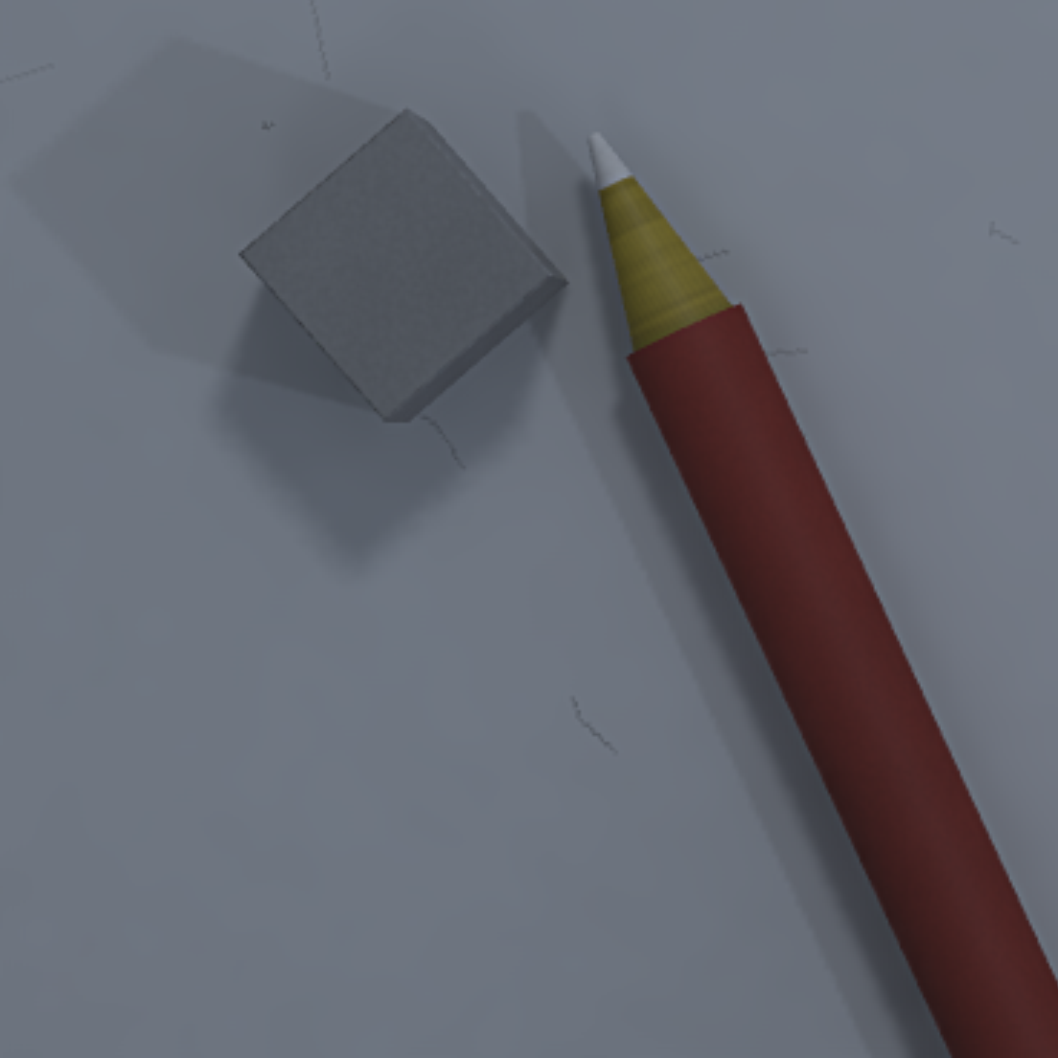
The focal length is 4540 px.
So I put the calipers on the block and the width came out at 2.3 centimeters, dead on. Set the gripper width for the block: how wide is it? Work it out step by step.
Real size ≈ 2.3 cm (from the question)
Answer: 2.3 cm
